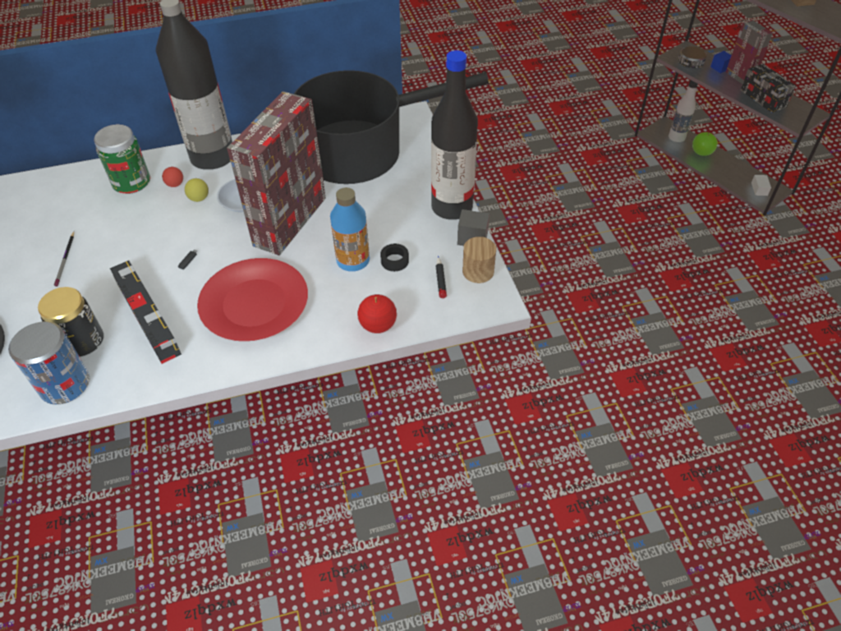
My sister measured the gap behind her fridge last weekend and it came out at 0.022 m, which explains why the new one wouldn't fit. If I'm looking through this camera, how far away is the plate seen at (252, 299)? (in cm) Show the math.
Actual span ≈ 17.5 cm
Opposite edges: (198, 299), (306, 299)
Span in the image = 306 − 198 = 108 px
Focal length ≈ 750 px
Depth = focal length × actual span ÷ span in the image = 750 × 17.5 ÷ 108 = 121.5 cm
